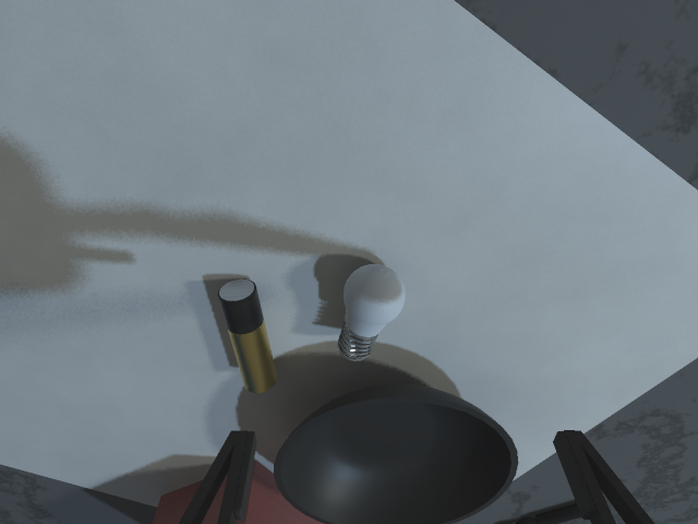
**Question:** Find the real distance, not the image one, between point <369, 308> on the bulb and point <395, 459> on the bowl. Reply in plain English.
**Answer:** Roughly 12 cm in a straight line.

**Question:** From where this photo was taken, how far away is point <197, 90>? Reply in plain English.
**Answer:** The camera is 13.9 cm from point <197, 90>.

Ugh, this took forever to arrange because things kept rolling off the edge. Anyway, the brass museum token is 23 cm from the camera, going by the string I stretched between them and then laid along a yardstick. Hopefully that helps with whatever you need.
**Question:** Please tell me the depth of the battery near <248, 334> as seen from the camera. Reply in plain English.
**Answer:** Close to 17.8 cm.

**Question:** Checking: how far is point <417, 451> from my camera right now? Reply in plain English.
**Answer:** Close to 23.9 cm.

